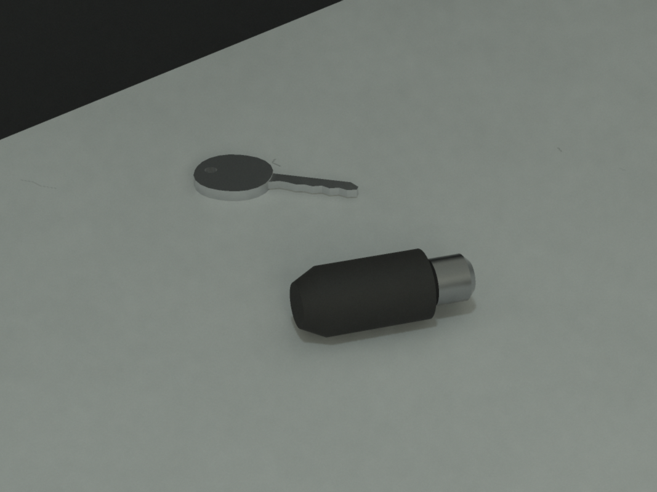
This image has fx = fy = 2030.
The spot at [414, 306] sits 22.4 inches from the camera.
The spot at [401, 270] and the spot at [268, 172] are 3.9 inches apart.
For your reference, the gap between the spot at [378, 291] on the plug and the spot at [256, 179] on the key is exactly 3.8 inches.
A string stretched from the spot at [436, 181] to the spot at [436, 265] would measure 3.3 inches.
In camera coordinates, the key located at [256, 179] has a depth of 25.3 inches.
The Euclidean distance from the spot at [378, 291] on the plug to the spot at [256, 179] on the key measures 3.8 inches.
